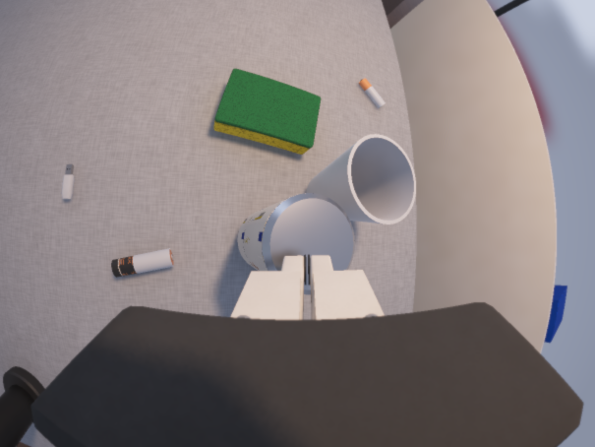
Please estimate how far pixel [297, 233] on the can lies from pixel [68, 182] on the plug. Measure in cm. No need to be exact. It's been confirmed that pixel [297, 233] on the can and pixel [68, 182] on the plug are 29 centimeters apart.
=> 29 centimeters
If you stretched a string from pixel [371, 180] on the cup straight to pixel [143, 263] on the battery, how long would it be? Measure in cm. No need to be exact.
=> approximately 29 centimeters
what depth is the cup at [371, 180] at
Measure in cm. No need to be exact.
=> approximately 30 centimeters
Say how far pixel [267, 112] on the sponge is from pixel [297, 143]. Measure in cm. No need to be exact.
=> approximately 5 centimeters
